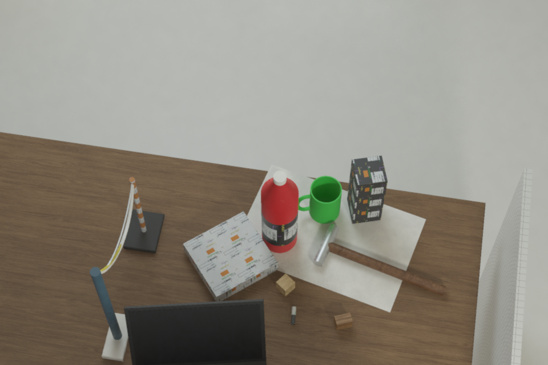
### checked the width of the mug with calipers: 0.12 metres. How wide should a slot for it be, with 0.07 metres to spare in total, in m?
0.19 metres

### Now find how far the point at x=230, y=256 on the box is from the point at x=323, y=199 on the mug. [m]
0.39 metres

